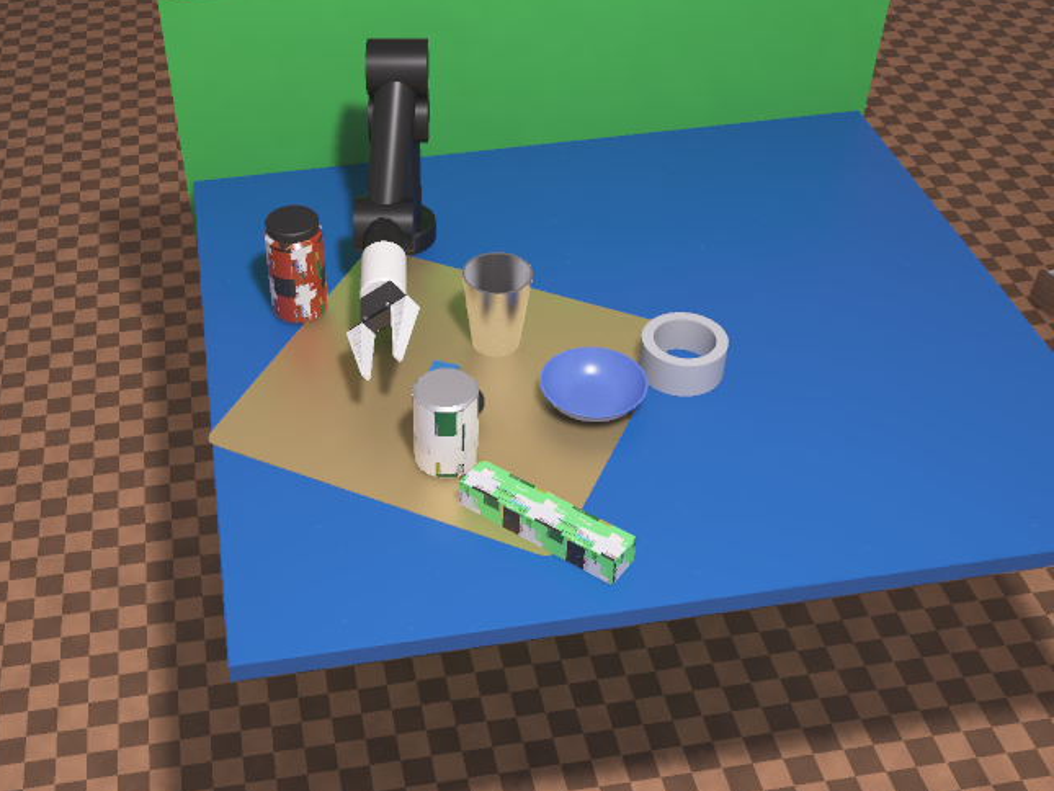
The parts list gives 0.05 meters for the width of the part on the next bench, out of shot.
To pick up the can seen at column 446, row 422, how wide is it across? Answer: 0.07 meters
